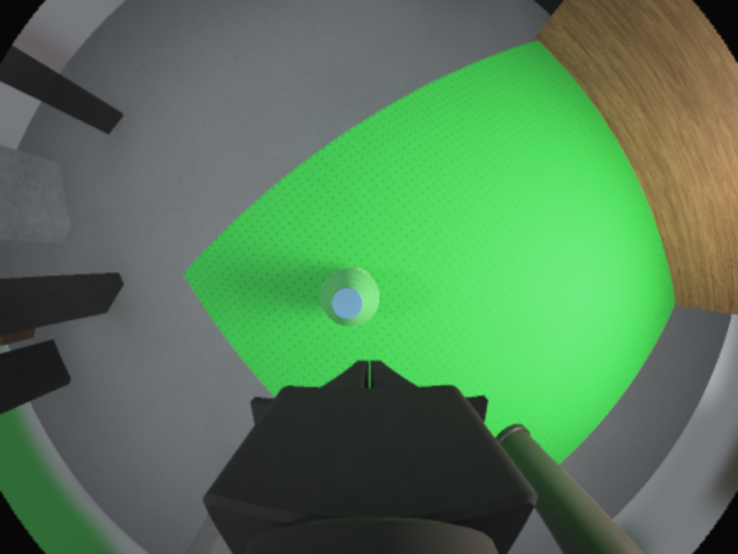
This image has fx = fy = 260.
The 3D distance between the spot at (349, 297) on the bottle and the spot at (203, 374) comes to 47 inches.
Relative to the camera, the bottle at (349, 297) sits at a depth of 10.2 inches.
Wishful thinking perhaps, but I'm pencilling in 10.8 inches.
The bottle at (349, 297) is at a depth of 10.2 inches.
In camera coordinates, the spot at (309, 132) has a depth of 39.9 inches.
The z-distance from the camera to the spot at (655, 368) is 44.9 inches.
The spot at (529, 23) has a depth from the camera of 39.5 inches.
